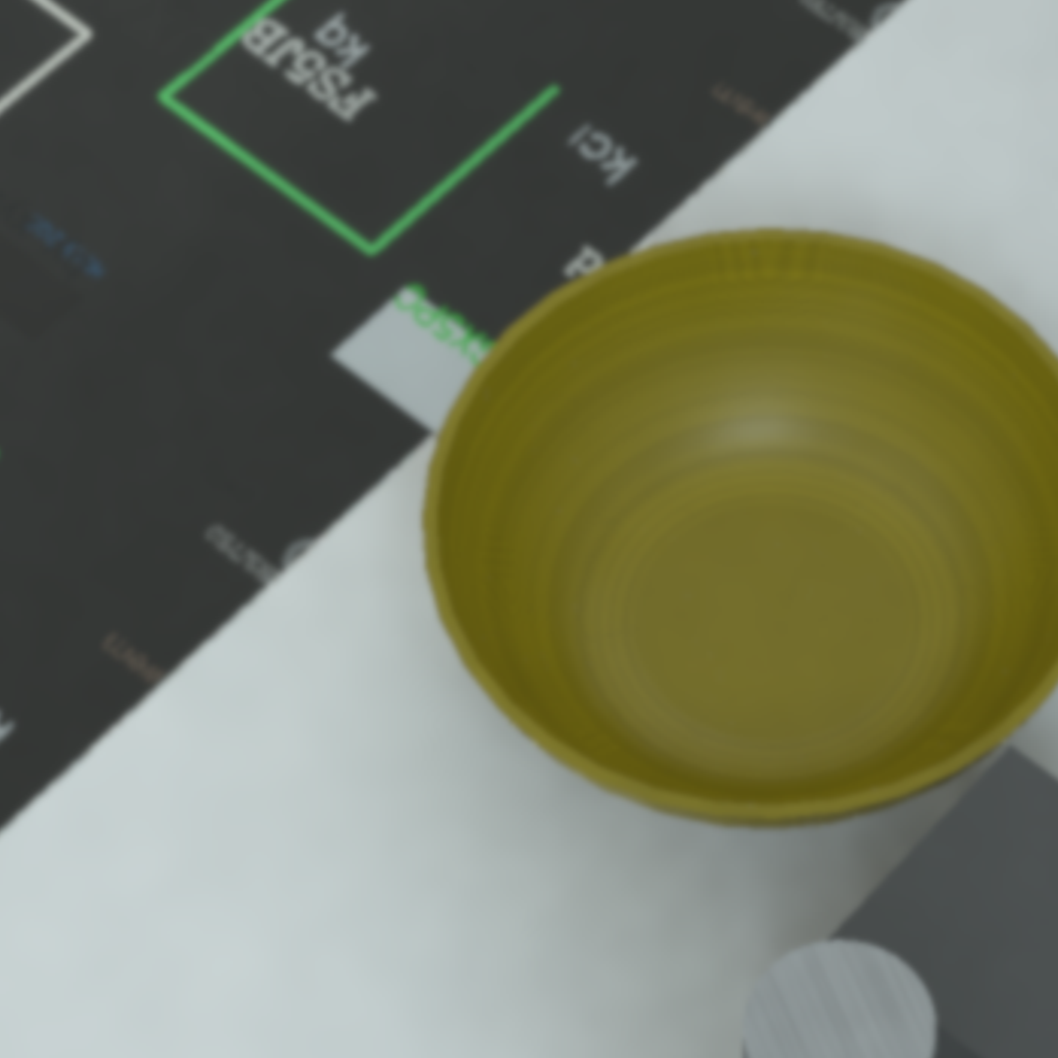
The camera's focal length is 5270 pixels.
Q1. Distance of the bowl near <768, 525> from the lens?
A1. Roughly 114 centimetres

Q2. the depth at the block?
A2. Roughly 101.8 centimetres

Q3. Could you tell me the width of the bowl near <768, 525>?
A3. Roughly 13.6 centimetres

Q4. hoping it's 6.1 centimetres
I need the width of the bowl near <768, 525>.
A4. Roughly 13.6 centimetres

